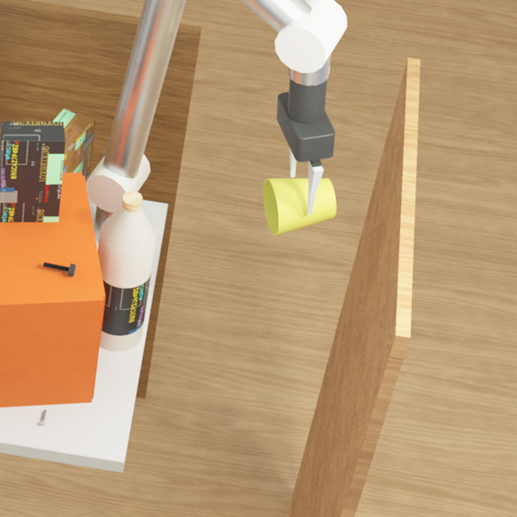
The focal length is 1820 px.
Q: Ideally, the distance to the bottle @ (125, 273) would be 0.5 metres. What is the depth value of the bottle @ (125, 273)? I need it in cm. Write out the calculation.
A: Physical span ≈ 7.8 cm
Edge pixels: (101, 268), (150, 274)
Apparent span = √((150 - 101)² + (274 - 268)²) = 49 px
Depth = focal length · physical span / apparent span = 1820 · 7.8 / 49 = 289.7 cm
